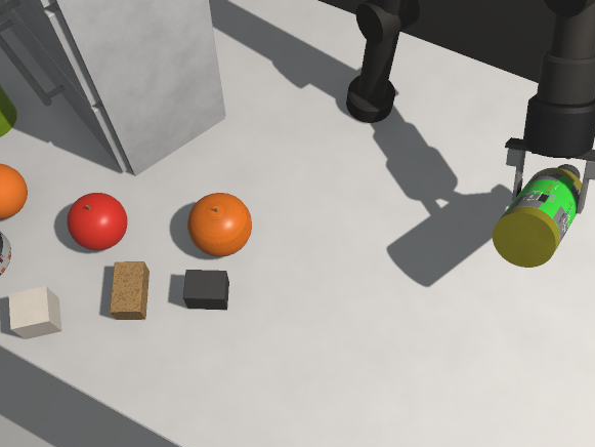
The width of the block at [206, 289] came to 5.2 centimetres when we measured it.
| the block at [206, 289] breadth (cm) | 5.2 |
